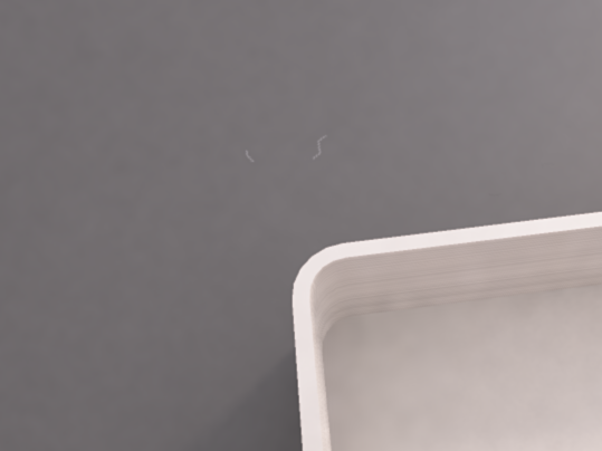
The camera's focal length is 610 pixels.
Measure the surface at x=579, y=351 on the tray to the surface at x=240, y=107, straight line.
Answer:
Approx. 163 millimetres
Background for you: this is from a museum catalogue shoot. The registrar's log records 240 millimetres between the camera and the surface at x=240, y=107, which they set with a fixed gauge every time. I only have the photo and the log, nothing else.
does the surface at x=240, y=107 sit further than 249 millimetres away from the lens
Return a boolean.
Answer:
False
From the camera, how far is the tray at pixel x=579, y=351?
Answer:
Approx. 172 millimetres
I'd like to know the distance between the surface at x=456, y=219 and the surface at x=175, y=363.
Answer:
Approx. 101 millimetres
